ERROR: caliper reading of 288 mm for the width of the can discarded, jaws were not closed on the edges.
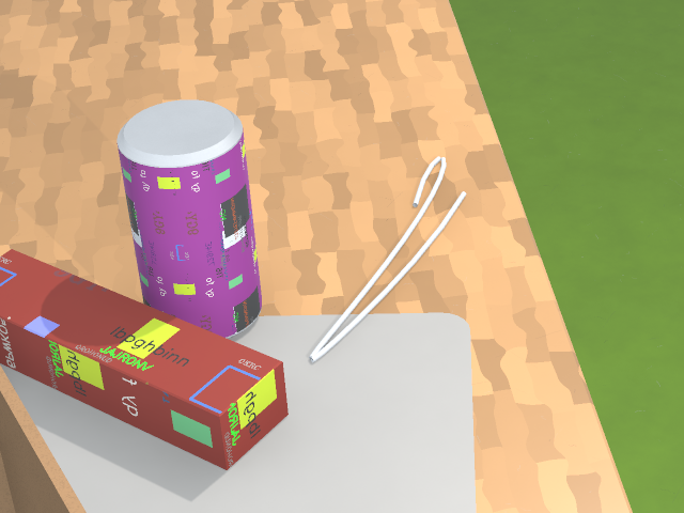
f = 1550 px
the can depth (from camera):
801 mm
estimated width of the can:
64 mm
